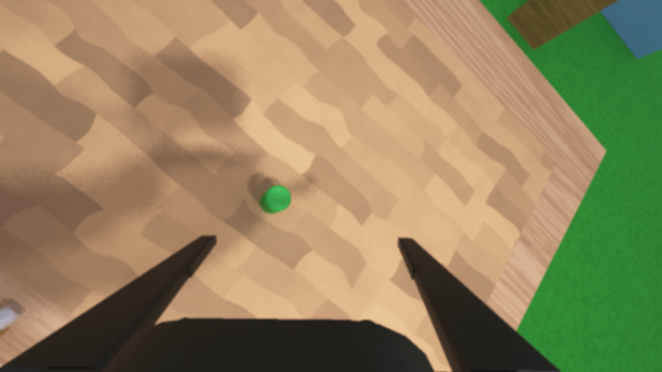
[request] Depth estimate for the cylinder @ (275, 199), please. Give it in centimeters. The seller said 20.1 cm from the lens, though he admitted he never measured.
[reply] 25.2 cm.
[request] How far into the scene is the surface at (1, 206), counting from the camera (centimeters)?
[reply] The surface at (1, 206) sits about 23.1 cm away.
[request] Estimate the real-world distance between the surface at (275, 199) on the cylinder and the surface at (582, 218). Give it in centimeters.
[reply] Around 172.4 cm.
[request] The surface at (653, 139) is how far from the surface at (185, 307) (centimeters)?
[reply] It's about 243.1 cm.
